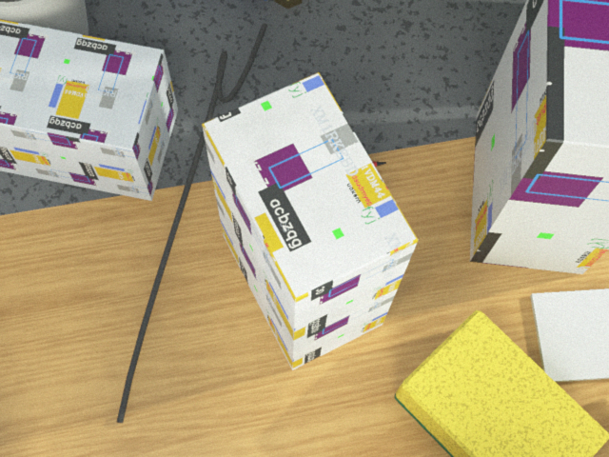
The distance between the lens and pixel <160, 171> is 562 millimetres.
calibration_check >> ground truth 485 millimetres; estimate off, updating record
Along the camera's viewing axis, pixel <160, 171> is 485 millimetres out.
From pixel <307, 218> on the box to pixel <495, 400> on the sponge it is 144 millimetres.
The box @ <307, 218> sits 335 millimetres from the camera.
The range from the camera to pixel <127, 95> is 429 millimetres.
